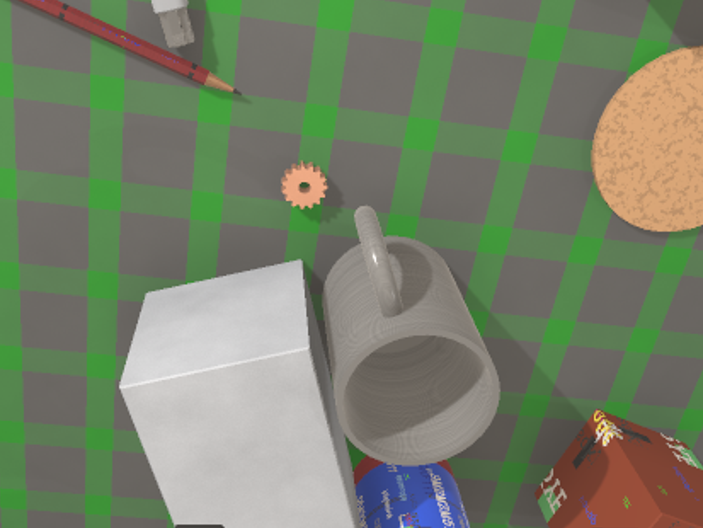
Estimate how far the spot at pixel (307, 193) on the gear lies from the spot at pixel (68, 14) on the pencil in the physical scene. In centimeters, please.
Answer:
Just about 13.3 centimetres.
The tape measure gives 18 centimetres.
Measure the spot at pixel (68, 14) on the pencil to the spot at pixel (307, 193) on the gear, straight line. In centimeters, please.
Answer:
Straight line: 18 centimetres.
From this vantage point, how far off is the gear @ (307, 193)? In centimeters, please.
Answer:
The depth is 54 centimetres.
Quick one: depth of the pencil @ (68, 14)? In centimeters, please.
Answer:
Depth: 48.1 centimetres.
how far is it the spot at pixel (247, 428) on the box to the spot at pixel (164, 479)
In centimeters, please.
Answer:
I get 6.5 centimetres.
